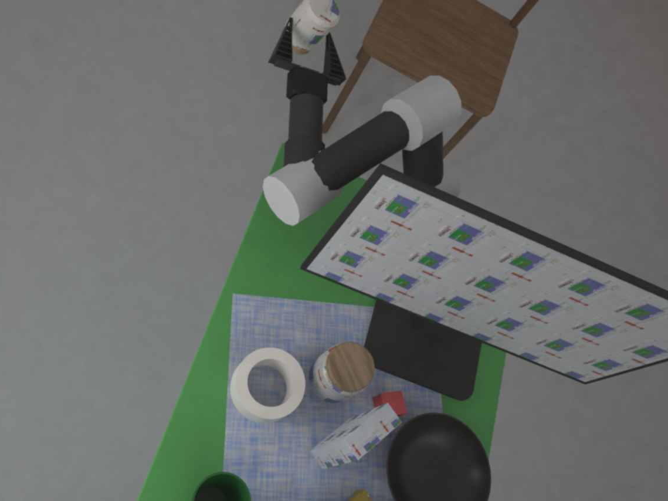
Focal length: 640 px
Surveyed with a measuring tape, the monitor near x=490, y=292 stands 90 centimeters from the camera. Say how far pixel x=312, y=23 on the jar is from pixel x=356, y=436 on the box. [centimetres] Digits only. 60.9
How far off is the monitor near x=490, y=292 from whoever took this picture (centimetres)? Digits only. 90
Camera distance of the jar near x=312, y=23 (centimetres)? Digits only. 97.1
